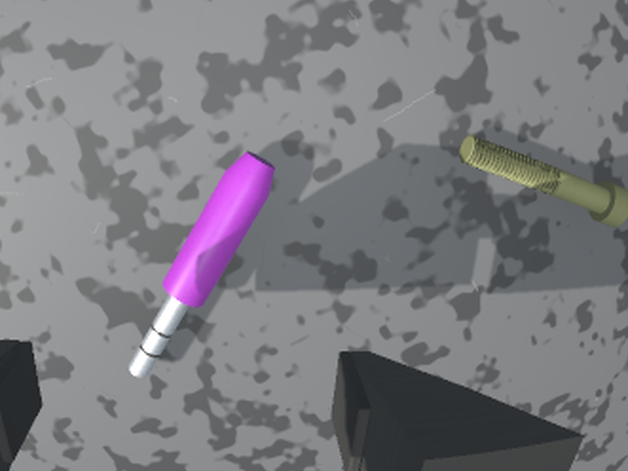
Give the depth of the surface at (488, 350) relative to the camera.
161 mm.
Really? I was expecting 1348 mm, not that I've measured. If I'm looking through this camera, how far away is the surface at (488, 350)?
161 mm.
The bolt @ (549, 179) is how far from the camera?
136 mm.
